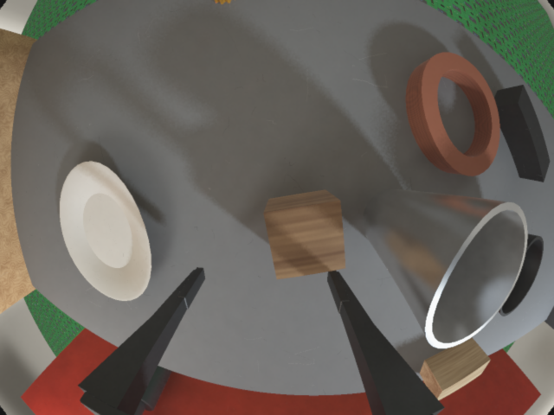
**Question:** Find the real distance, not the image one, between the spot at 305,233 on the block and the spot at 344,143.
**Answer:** 3 inches

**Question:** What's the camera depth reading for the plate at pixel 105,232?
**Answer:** 6.5 inches

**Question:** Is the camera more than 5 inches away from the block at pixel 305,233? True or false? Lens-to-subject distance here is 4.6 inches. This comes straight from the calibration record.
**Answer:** False

